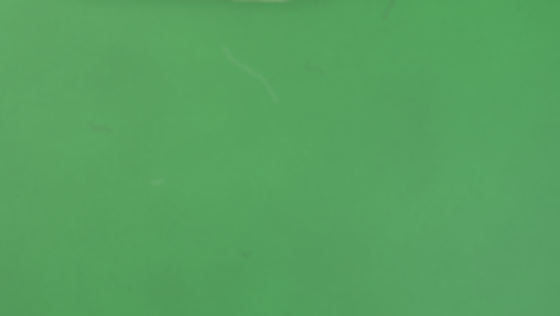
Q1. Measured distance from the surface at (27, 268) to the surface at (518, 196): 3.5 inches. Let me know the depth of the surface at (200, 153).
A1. 7.1 inches

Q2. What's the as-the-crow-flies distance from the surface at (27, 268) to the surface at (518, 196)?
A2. 3.5 inches

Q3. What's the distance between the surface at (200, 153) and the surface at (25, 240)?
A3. 1.3 inches

